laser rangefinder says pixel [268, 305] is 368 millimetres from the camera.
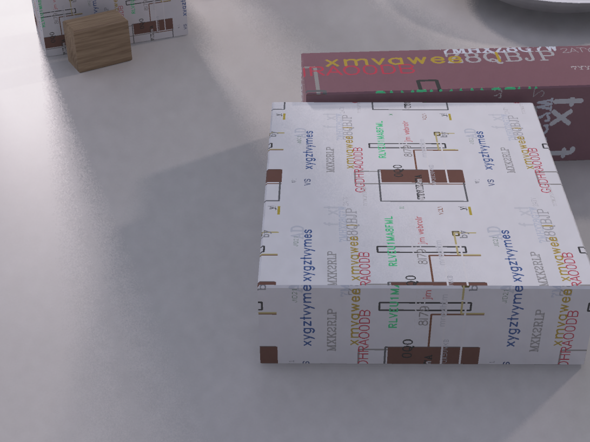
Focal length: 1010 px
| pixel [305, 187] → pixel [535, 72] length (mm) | 146 |
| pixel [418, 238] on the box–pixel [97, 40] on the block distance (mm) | 274 |
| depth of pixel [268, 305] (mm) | 368 |
